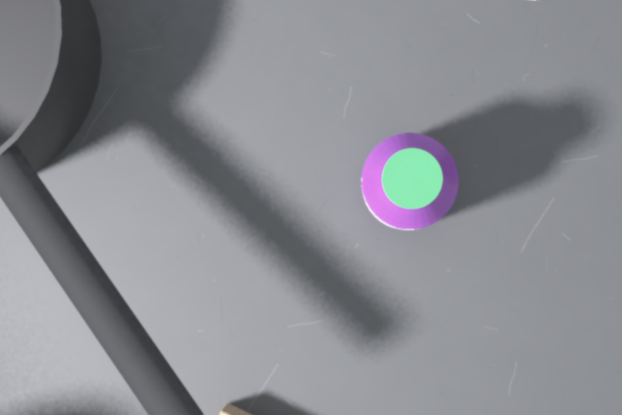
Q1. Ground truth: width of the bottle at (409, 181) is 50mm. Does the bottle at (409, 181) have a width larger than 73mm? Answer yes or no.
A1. no

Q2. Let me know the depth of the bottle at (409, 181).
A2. 548mm

